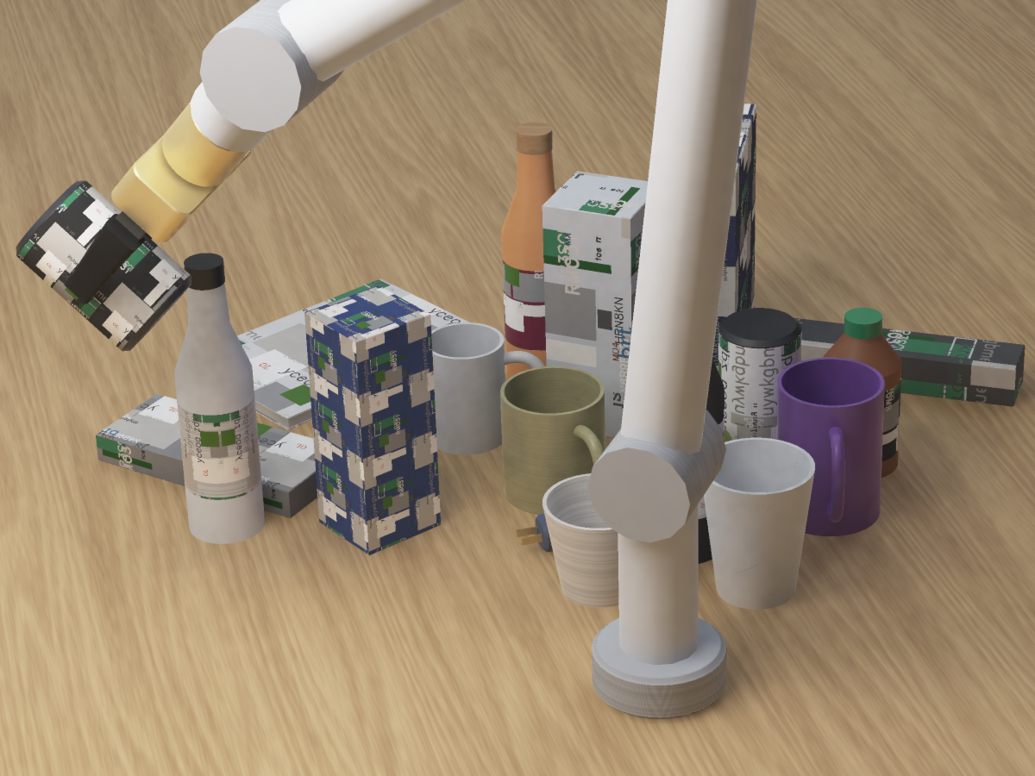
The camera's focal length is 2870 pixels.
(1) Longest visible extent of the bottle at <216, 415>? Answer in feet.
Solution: Around 0.8 feet.
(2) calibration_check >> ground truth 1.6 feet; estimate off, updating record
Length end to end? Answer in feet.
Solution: 1.6 feet.
